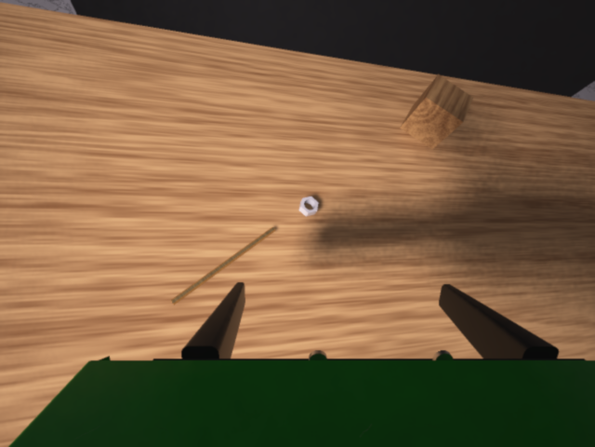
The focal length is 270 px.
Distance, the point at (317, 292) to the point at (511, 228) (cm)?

21

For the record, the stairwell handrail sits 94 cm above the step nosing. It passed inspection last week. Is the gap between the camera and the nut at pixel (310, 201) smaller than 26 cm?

yes

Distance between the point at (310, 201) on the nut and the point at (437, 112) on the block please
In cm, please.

14

